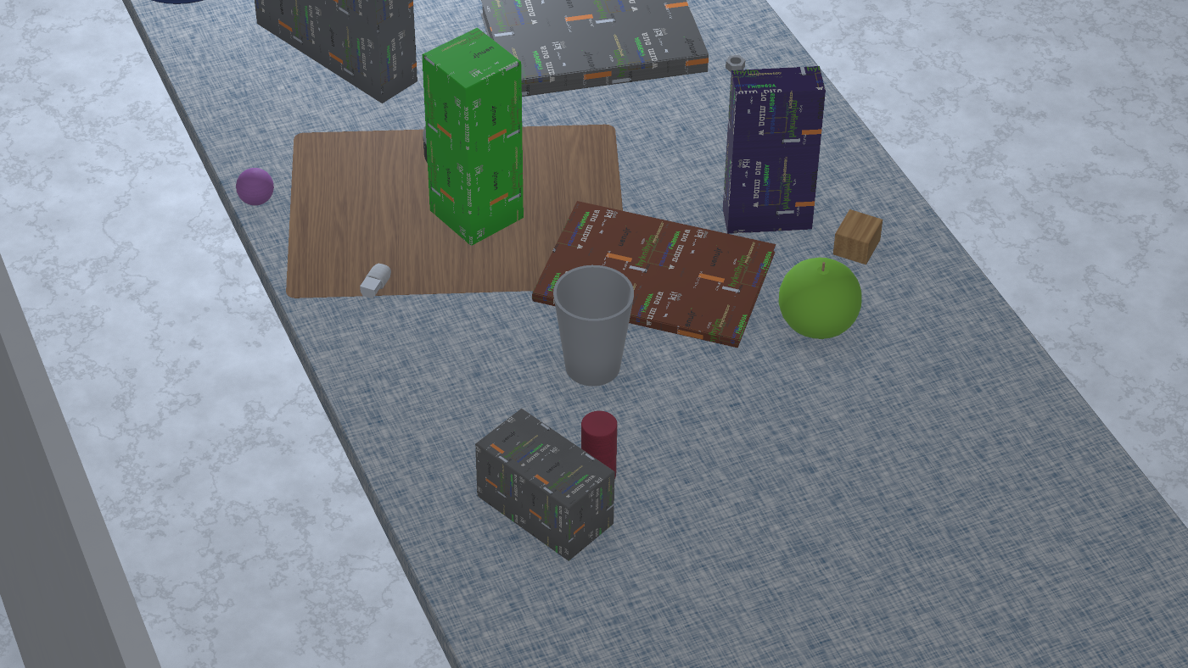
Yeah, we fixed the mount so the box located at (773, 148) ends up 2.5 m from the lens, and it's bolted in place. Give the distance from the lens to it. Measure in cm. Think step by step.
Distance = 250.0 cm, as given
Answer: 250.0 cm
